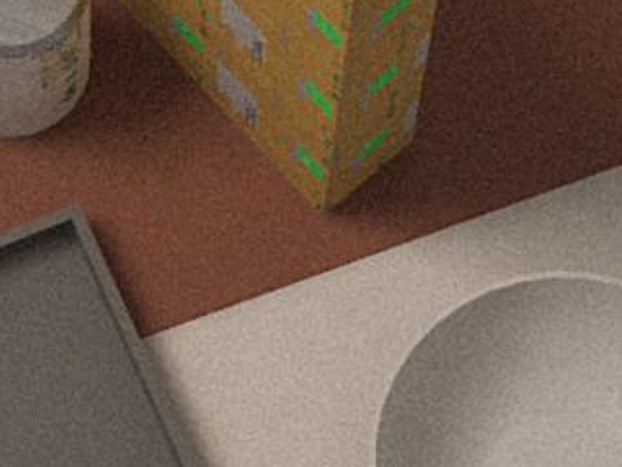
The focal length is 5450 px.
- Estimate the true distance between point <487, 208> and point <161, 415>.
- about 0.19 meters
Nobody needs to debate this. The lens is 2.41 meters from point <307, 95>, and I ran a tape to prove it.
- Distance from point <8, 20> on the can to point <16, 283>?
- about 0.14 meters
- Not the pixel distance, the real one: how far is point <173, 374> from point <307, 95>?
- about 0.16 meters
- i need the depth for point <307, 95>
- 2.41 meters
